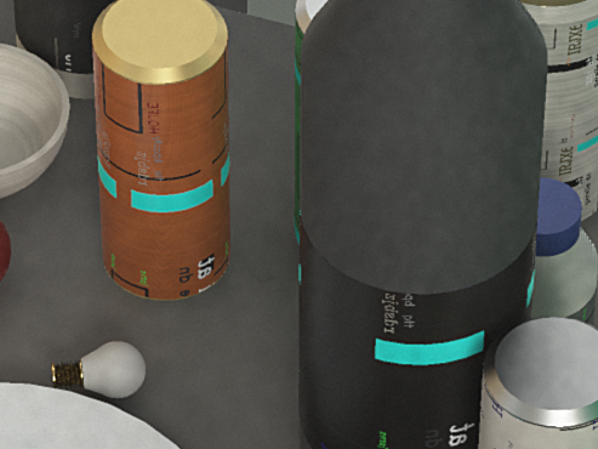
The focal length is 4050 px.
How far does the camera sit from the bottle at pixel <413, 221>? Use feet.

4.7

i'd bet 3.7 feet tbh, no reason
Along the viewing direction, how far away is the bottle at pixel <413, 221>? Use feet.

4.7

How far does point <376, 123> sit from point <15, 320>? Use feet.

1

